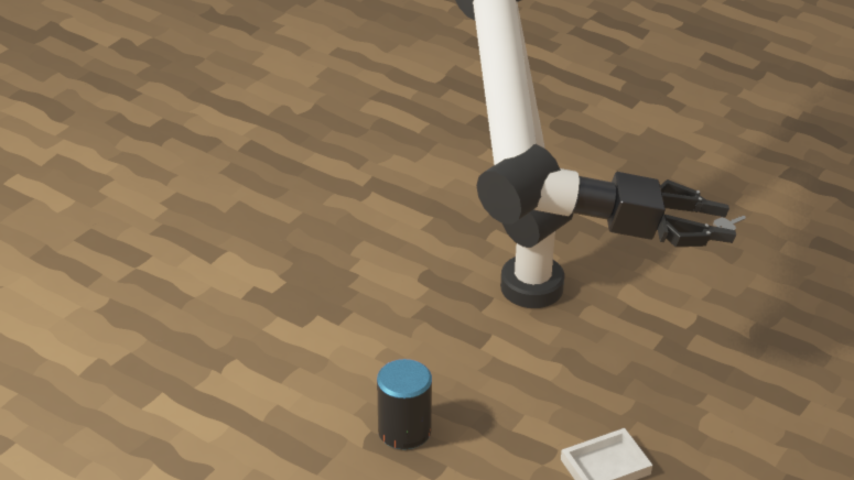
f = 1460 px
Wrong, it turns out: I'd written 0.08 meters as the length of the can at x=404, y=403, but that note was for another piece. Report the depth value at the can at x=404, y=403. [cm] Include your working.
Real size ≈ 12.4 cm
Edge pixels: (404, 359), (404, 448)
Size in pixels = 448 − 359 = 89 px
Distance from the camera = focal length × real size ÷ size in pixels = 1460 × 12.4 ÷ 89 = 203.4 cm
